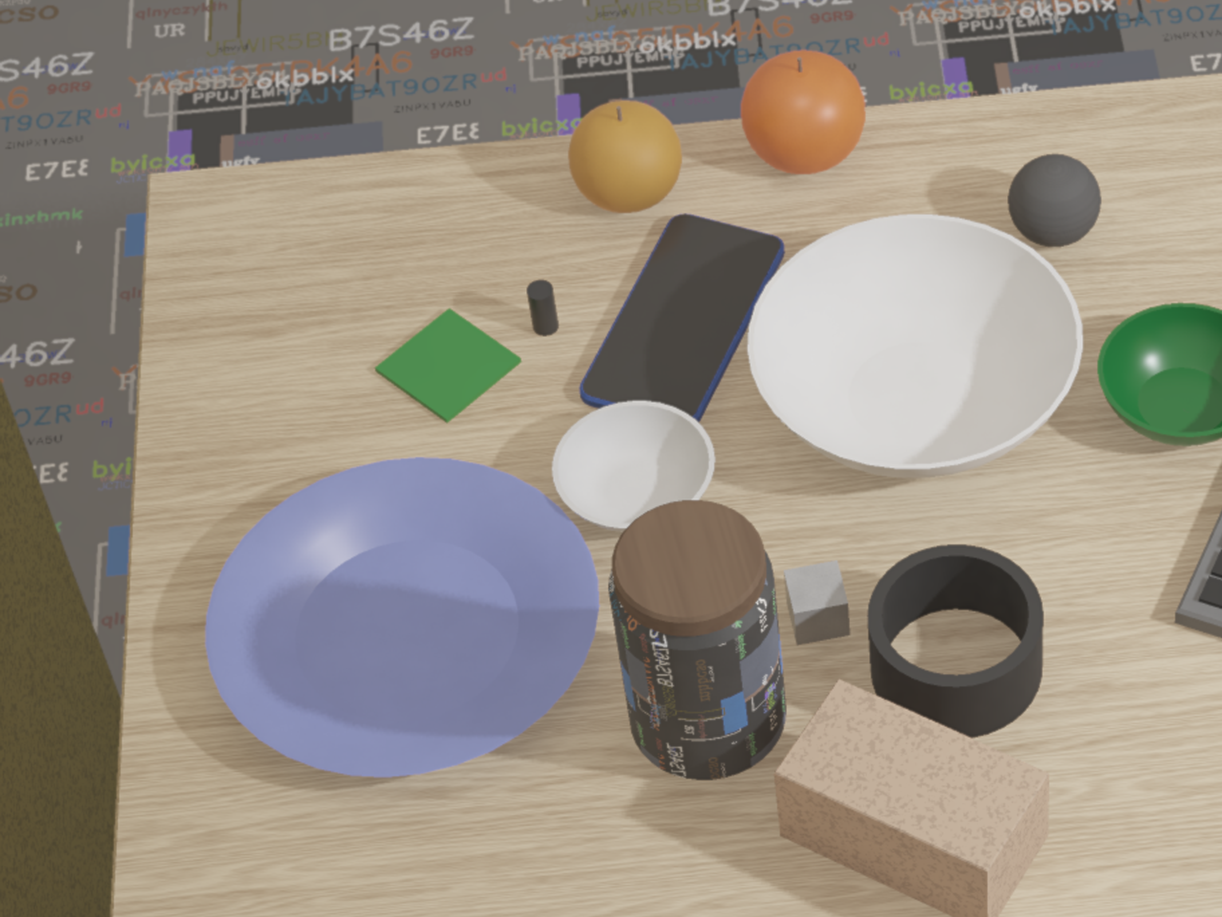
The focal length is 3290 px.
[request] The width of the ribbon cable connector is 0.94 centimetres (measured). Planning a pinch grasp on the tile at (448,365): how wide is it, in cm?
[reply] 6 centimetres, roughly.
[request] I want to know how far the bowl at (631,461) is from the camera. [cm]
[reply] Estimated at 182 centimetres.
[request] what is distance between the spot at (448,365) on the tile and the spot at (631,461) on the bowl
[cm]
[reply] My estimate is 13 centimetres.
